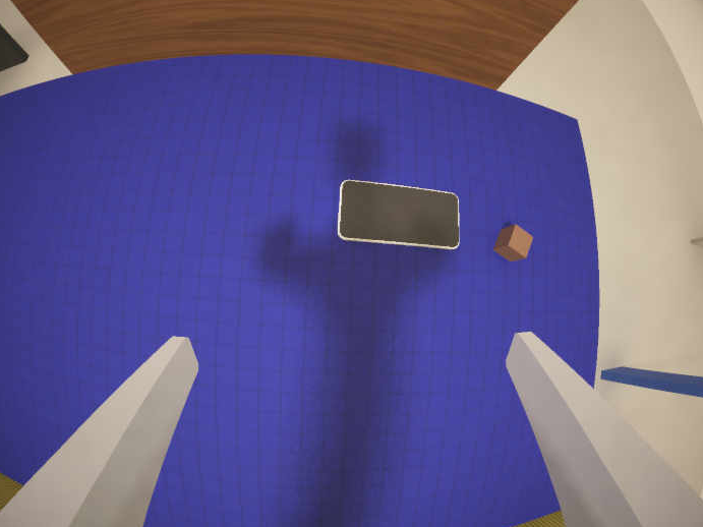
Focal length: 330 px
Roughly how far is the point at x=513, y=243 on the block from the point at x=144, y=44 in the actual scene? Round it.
Approx. 96 centimeters
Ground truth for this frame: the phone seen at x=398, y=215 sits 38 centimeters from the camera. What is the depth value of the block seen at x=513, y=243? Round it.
Approx. 37 centimeters
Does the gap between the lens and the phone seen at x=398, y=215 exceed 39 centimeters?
No
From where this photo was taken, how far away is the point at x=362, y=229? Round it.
Approx. 37 centimeters
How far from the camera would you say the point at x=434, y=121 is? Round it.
Approx. 41 centimeters
